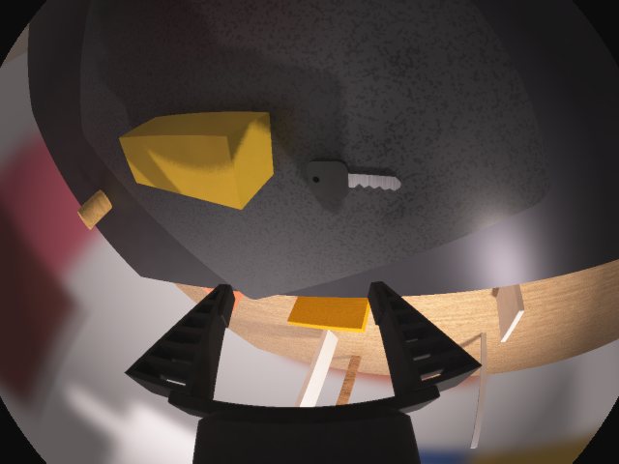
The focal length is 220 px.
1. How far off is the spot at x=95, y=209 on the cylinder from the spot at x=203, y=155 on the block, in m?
0.39
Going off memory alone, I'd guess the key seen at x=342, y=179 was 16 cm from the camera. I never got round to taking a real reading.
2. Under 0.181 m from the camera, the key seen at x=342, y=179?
yes
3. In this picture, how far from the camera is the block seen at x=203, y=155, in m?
0.089
